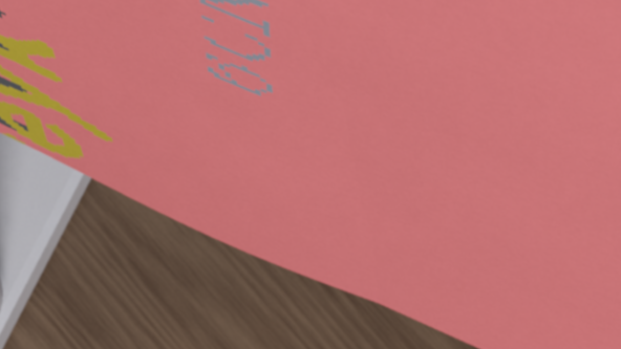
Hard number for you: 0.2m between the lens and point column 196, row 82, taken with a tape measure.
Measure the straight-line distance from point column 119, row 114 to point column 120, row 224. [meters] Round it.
It comes to 0.24m.

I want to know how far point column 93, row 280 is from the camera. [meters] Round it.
It's 0.45m away.

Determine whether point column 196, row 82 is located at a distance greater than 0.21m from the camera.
no

